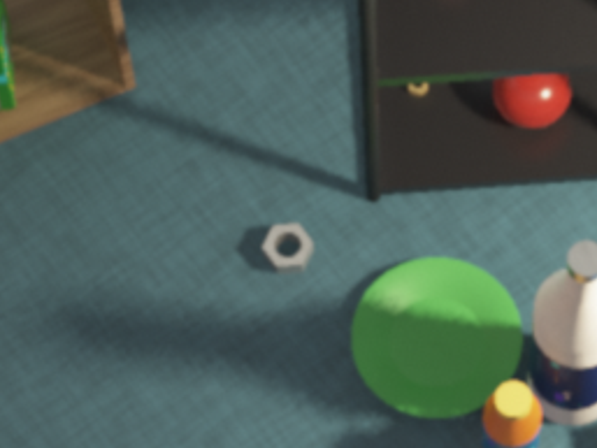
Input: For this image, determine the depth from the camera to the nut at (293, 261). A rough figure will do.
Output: 300 centimetres
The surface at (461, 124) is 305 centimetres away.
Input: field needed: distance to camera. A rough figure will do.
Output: 305 centimetres
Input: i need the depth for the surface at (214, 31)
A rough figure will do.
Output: 311 centimetres
